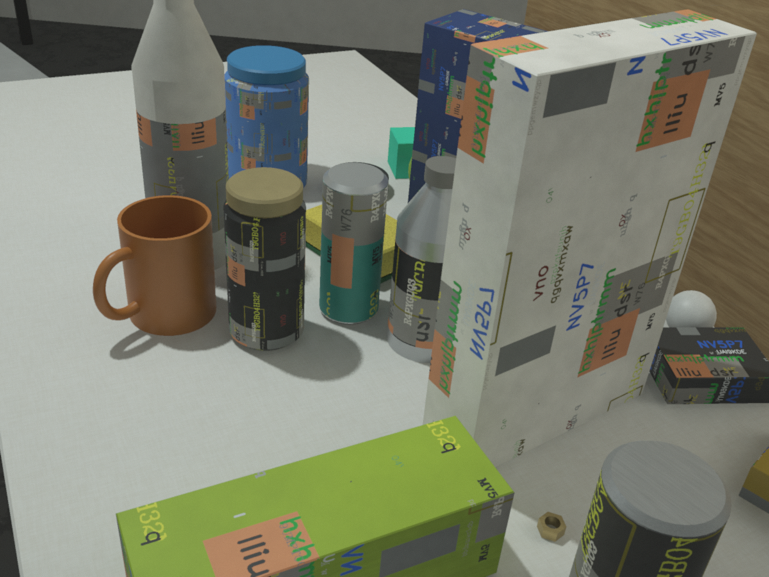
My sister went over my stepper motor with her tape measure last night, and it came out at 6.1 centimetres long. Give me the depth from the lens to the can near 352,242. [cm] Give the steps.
True size ≈ 13.9 cm
Opposite edges: (344, 324), (357, 163)
Apparent size = √((357 - 344)² + (324 - 163)²) = 162 px
Focal length ≈ 830 px
Depth = focal length × true size / apparent size = 830 × 13.9 / 162 = 71.2 cm
